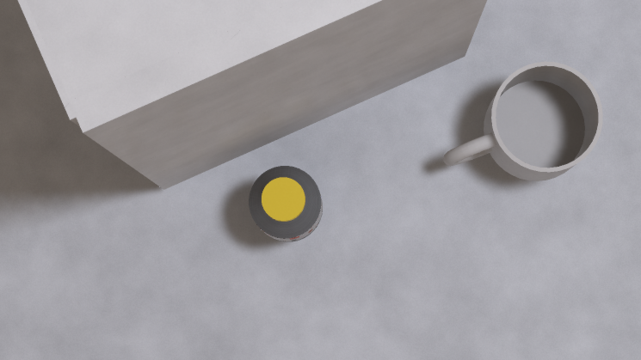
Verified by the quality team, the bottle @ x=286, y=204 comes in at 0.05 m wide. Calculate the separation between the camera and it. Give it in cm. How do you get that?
Physical size ~ 5.0 cm (from the question)
Opposite edges: (259, 176), (313, 230)
Apparent size = sqrt((313 - 259)**2 + (230 - 176)**2) = 76 px
Focal length ~ 2270 px
Distance = focal length * physical size / apparent size = 2270 * 5.0 / 76 = 149.3 cm
